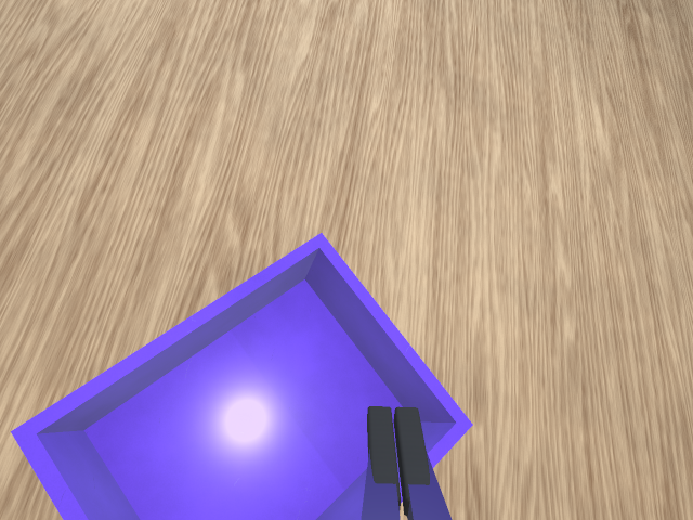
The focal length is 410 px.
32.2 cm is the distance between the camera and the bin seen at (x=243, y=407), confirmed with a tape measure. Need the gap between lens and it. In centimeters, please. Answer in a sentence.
The distance between the lens and the bin seen at (x=243, y=407) is 32.2 cm.
